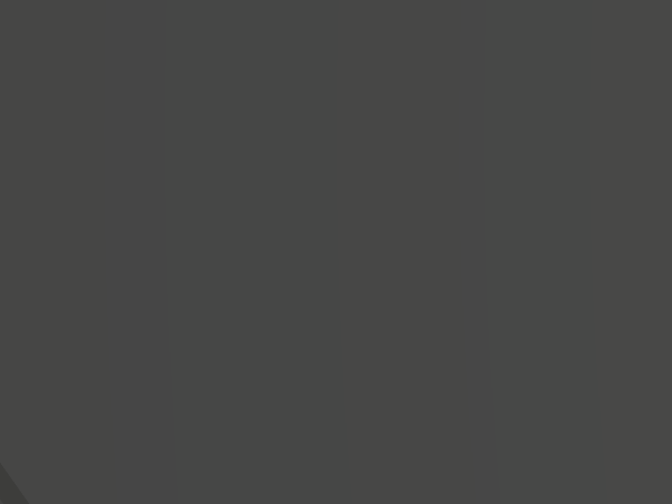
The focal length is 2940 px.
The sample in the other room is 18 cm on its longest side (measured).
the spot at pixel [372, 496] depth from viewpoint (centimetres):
78
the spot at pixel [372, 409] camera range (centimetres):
78
